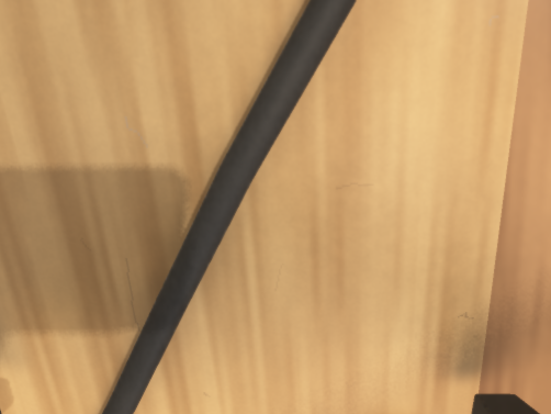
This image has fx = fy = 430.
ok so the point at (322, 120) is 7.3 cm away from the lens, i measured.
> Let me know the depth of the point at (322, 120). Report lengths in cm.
7.3 cm
